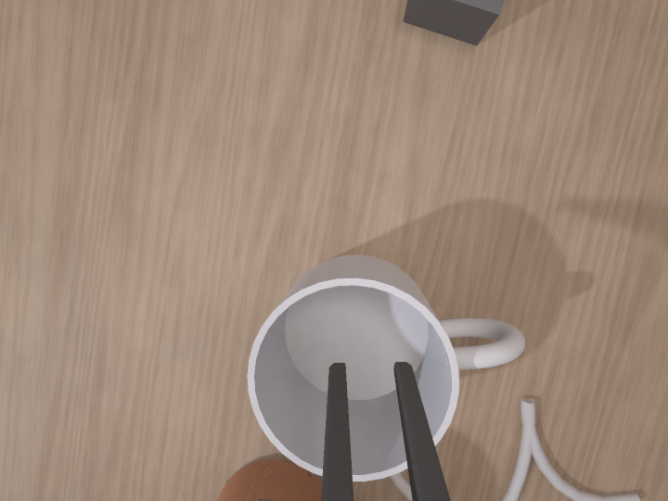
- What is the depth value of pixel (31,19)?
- Maybe 258 mm.
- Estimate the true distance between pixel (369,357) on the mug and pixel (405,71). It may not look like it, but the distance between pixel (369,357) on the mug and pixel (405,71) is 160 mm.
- No need to estimate: it's 160 mm.
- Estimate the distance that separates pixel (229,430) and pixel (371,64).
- I get 229 mm.
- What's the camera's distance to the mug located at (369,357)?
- The camera is 260 mm from the mug located at (369,357).
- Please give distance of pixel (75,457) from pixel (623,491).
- It comes to 332 mm.
